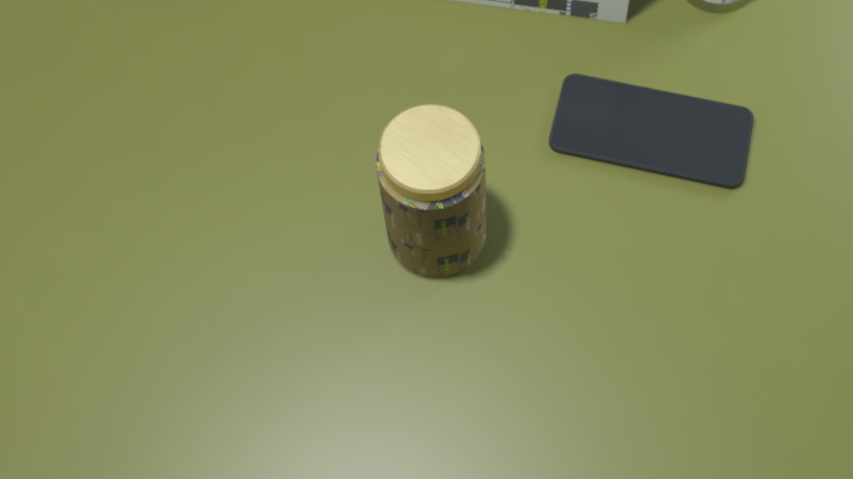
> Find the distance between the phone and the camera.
Roughly 1018 millimetres.
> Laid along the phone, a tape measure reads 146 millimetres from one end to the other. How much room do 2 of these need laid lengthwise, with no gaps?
292 millimetres.
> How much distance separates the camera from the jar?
Roughly 780 millimetres.
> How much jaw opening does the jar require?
Roughly 68 millimetres.
